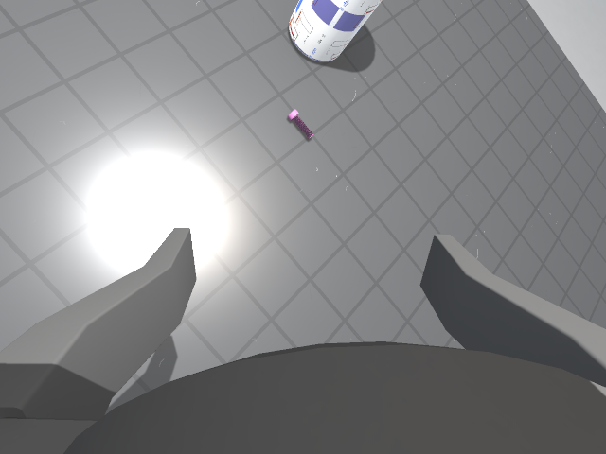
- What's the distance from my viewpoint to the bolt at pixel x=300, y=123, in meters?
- 0.27m
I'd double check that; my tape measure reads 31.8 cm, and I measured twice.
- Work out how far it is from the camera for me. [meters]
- 0.318m
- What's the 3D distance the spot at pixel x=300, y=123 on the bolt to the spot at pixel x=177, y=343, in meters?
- 0.22m
